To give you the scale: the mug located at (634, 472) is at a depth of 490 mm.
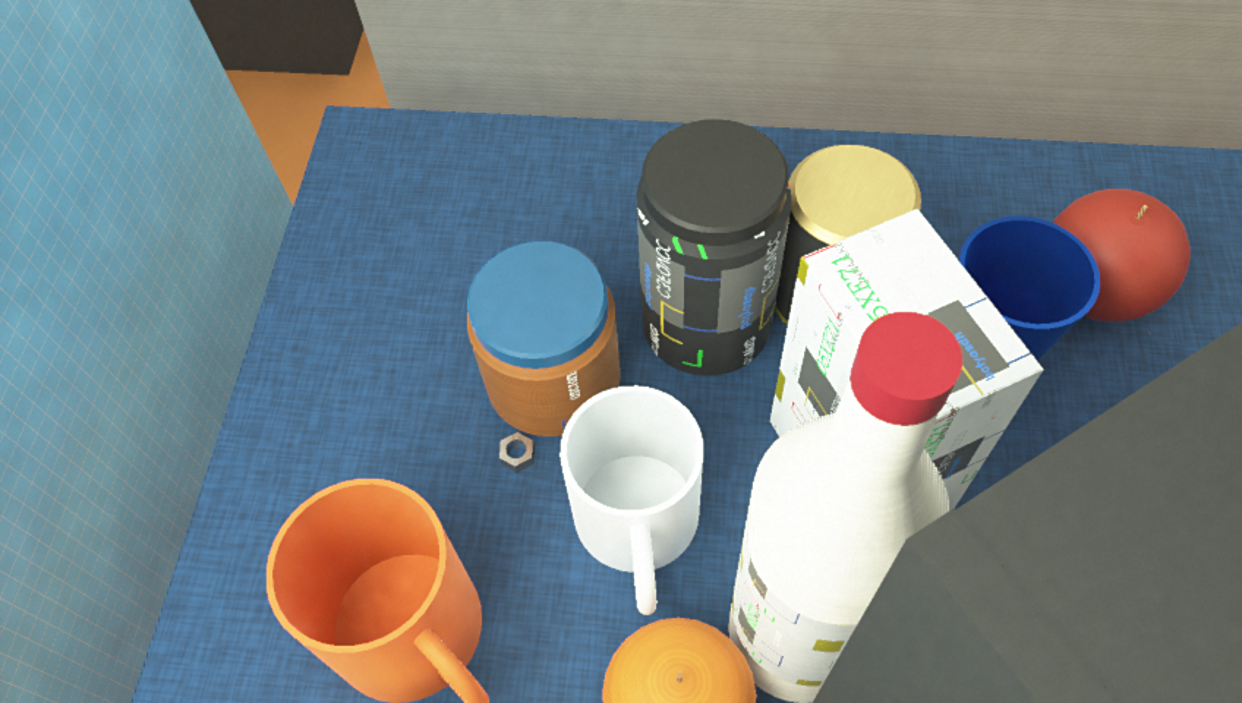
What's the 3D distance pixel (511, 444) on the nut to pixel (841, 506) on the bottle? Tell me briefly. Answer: 239 mm
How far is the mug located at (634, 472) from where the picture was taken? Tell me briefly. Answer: 490 mm from the camera.
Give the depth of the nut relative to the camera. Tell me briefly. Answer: The depth is 499 mm.
